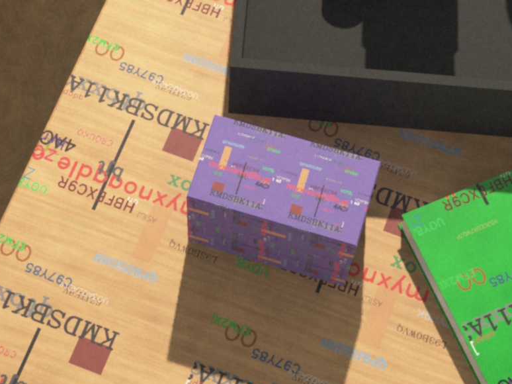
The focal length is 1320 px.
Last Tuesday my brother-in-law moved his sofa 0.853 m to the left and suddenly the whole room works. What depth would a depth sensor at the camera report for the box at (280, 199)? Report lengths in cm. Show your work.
Real size ≈ 11.5 cm
Edge pixels: (194, 174), (362, 224)
Size in the image = √((362 − 194)² + (224 − 174)²) = 175 px
Depth = focal length × real size ÷ size in the image = 1320 × 11.5 ÷ 175 = 86.7 cm
